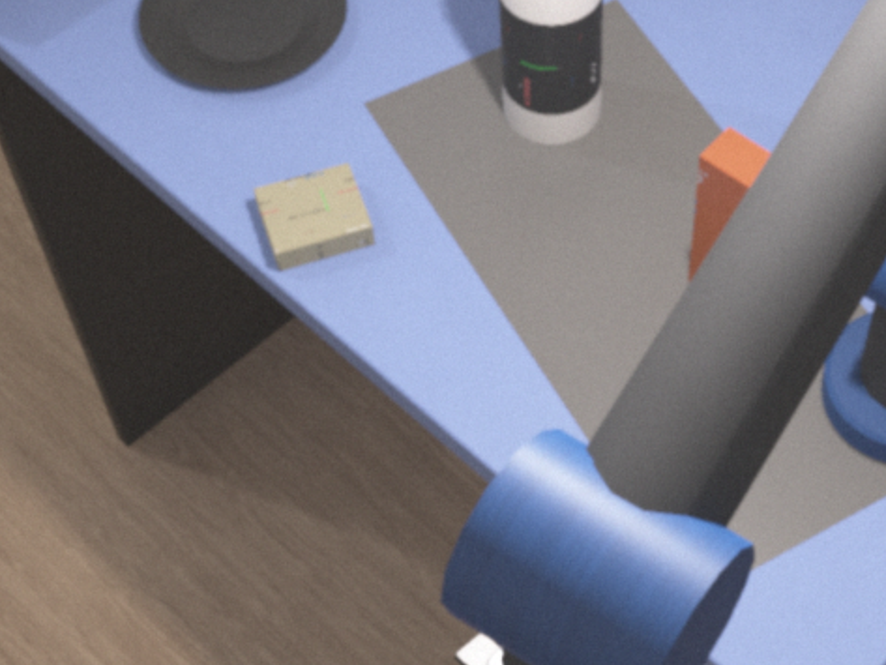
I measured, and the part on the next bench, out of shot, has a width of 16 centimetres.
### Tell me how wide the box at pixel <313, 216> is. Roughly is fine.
8 centimetres

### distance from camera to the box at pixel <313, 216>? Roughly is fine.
153 centimetres

